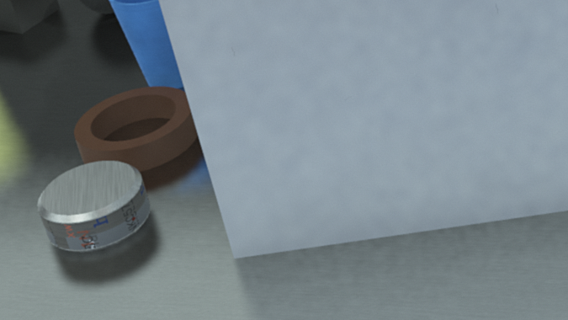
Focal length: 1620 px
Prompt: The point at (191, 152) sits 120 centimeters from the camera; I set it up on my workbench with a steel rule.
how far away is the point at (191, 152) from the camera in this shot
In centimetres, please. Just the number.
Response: 120

